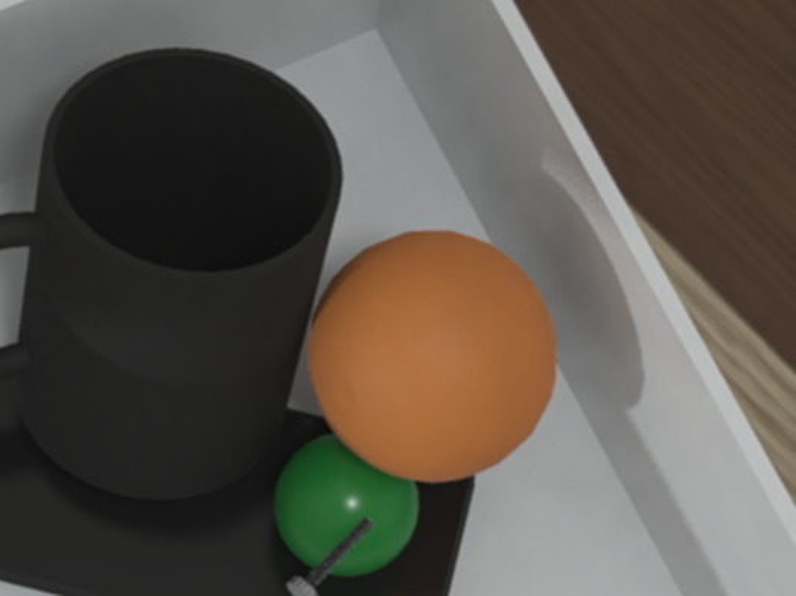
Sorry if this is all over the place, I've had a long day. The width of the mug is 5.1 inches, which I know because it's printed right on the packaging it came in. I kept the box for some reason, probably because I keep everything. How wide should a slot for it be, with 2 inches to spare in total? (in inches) 7.1 inches
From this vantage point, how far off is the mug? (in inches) About 32.4 inches
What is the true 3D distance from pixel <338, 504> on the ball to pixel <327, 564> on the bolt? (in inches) About 0.7 inches
